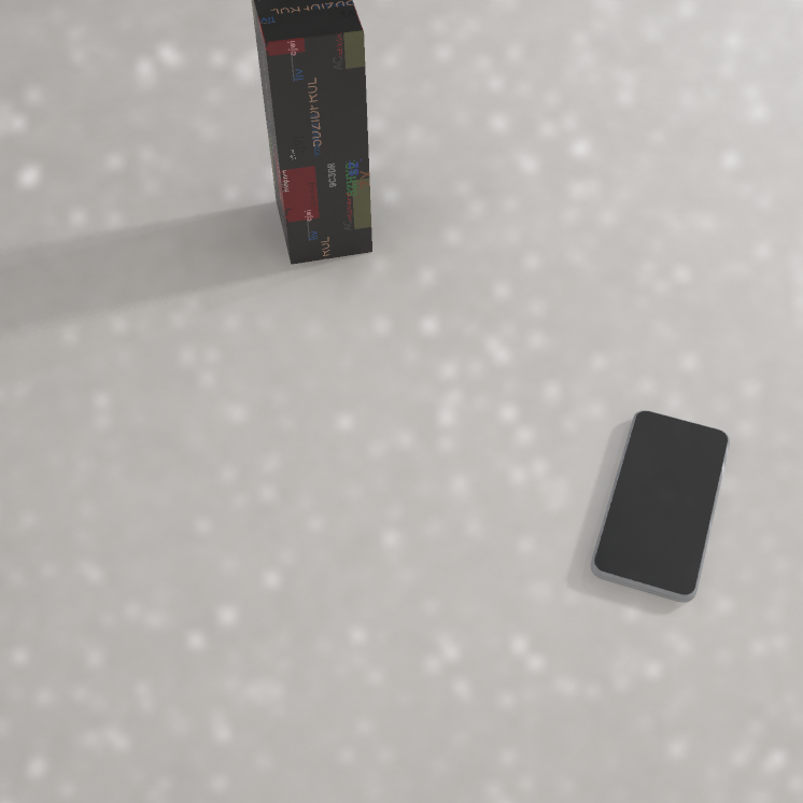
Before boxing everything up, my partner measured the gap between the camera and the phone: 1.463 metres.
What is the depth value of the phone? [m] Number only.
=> 1.463
